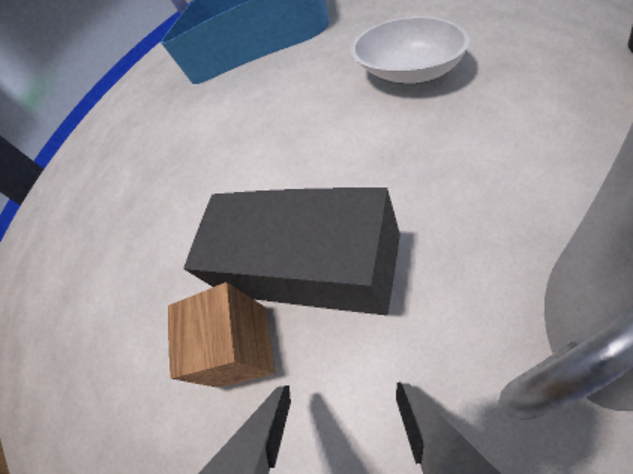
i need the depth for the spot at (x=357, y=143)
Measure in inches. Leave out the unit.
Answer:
7.5
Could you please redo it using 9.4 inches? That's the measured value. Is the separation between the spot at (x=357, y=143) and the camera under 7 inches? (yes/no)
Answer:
no
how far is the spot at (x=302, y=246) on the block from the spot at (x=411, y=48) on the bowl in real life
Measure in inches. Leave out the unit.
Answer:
9.3
